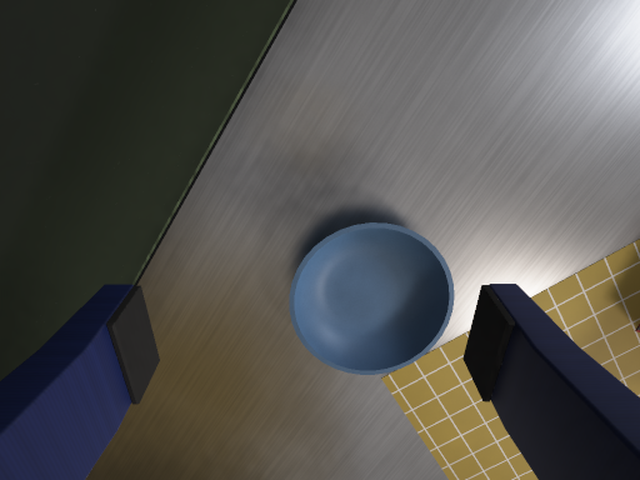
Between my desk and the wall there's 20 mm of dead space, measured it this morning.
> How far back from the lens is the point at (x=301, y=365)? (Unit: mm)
258 mm
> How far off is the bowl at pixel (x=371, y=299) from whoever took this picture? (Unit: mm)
242 mm
